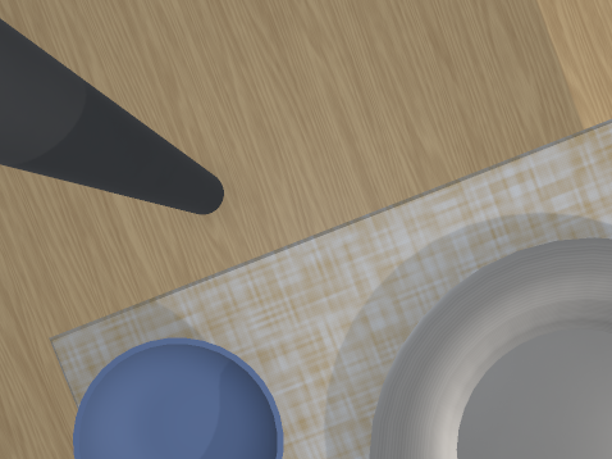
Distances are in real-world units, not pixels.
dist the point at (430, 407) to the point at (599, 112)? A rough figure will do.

The distance is about 103 centimetres.

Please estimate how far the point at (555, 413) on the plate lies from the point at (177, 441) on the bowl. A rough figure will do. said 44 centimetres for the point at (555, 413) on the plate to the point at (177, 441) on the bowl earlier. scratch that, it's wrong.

Somewhere around 20 centimetres.

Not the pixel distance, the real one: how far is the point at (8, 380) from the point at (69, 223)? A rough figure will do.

36 centimetres or so.

